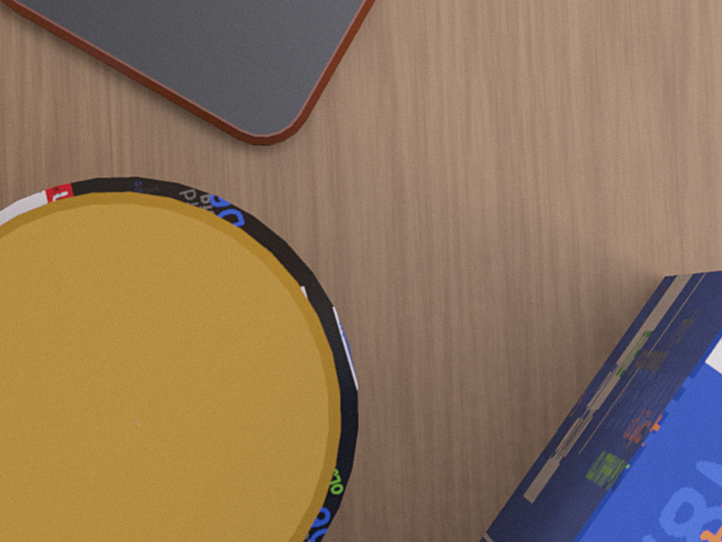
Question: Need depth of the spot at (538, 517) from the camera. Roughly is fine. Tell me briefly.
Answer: The z-distance from the camera to the spot at (538, 517) is 65 centimeters.

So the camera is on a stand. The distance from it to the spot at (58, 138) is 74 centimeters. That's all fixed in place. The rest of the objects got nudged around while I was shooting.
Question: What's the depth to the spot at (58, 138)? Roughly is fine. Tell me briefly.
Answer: Seen from the camera, the spot at (58, 138) lies at a depth of 74 centimeters.

